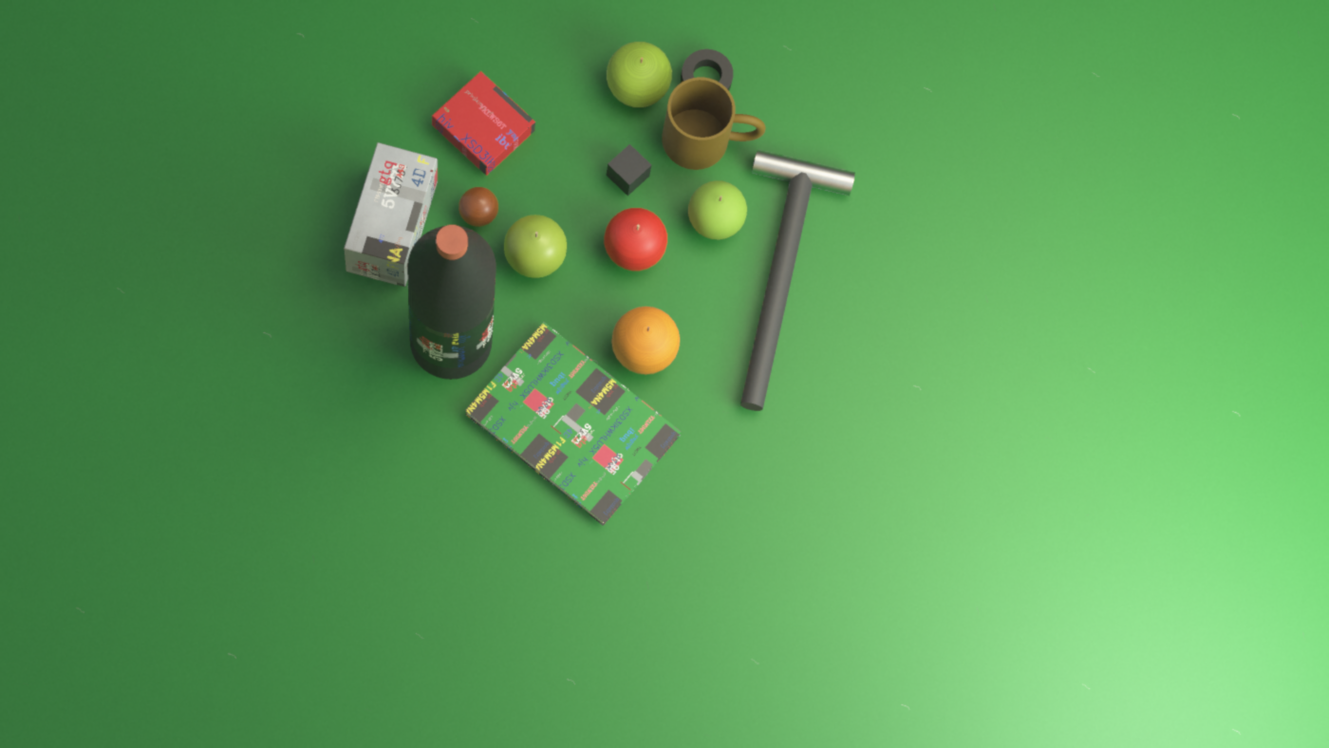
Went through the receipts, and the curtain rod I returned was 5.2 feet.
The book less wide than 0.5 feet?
yes
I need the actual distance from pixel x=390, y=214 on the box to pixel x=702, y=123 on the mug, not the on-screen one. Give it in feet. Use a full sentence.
Taking depth into account, pixel x=390, y=214 on the box and pixel x=702, y=123 on the mug are 1.2 feet apart.
